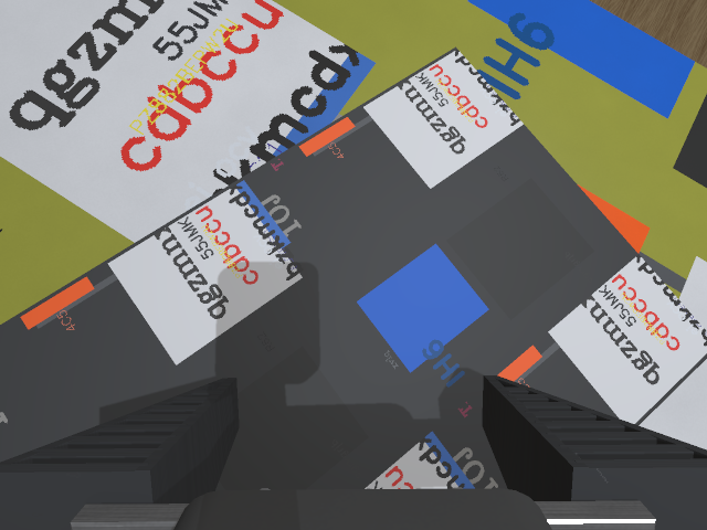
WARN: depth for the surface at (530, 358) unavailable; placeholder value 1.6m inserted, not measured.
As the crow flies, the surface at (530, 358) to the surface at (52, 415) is 0.17m.
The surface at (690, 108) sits 0.25m from the camera.
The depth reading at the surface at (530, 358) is 0.19m.
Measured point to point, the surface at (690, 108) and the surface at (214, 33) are 0.24m apart.
